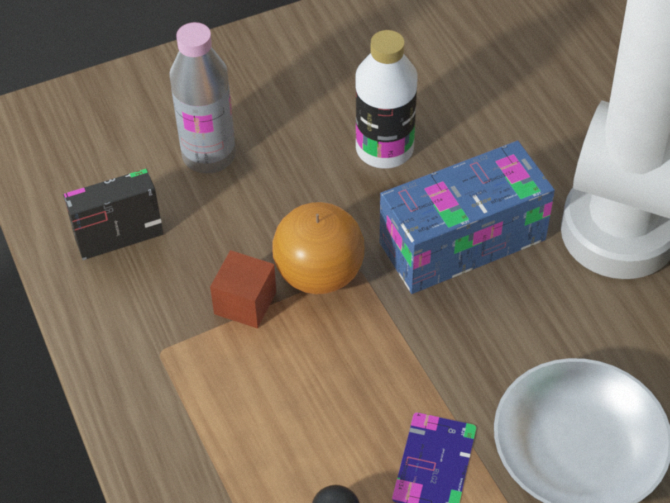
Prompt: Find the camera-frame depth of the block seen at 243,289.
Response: The block seen at 243,289 sits about 48 inches away.

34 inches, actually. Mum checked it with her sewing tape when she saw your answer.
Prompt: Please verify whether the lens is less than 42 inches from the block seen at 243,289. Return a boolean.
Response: True

